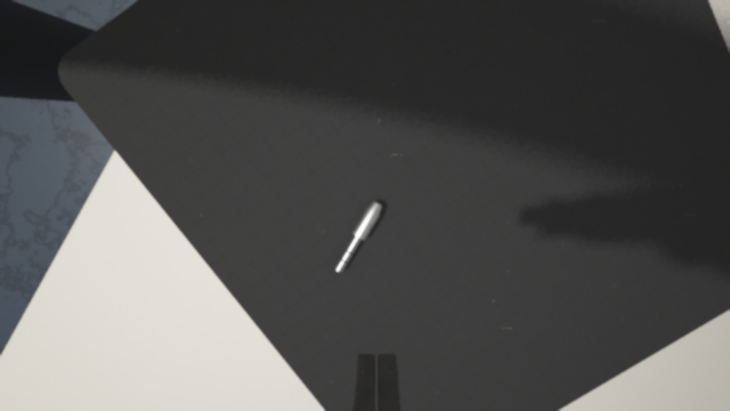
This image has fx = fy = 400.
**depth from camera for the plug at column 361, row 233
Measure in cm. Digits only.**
27.4

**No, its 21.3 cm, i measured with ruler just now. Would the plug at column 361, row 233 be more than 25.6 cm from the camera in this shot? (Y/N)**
N

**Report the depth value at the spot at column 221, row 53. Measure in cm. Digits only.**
19.8

